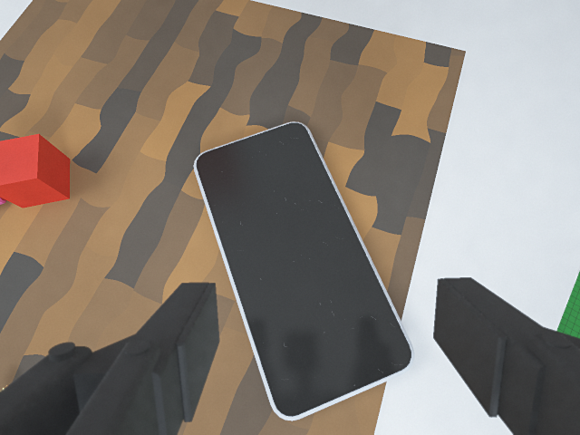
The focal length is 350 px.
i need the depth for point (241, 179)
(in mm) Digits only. 207
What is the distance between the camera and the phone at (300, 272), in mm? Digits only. 188
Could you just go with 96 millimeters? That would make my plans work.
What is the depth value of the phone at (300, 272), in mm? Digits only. 188
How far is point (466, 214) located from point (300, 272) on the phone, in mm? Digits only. 104
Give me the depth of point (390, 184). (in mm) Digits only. 213
